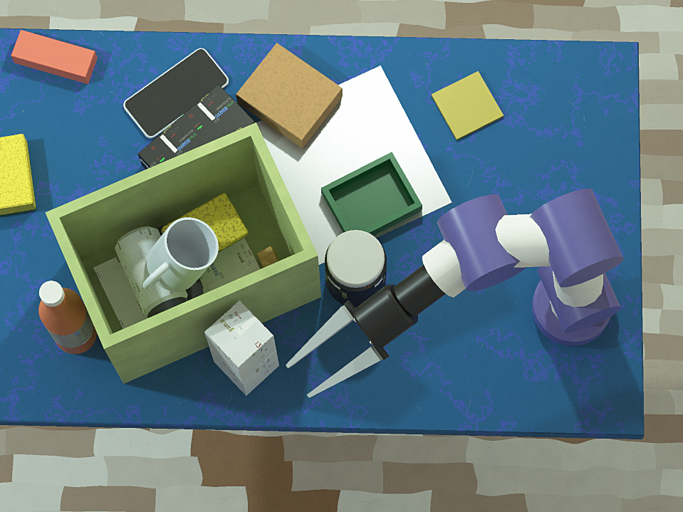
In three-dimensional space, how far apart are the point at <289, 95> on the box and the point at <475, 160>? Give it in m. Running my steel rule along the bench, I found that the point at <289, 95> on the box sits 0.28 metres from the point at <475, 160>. 0.28 metres
